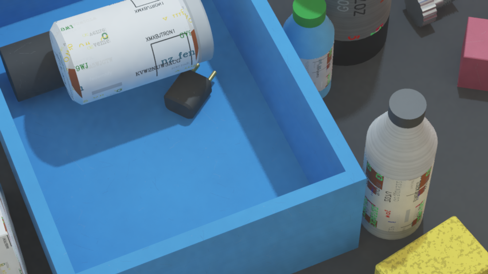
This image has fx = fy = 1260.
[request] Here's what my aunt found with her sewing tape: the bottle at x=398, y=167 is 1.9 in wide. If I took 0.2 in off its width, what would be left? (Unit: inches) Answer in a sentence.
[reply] Going by the figure you gave, it's 1.7 in.
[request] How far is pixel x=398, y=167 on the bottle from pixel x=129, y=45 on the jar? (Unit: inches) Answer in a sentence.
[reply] Going straight from pixel x=398, y=167 on the bottle to pixel x=129, y=45 on the jar covers 8.8 in.
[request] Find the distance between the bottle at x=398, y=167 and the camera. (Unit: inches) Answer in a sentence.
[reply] The distance between the lens and the bottle at x=398, y=167 is 34 in.
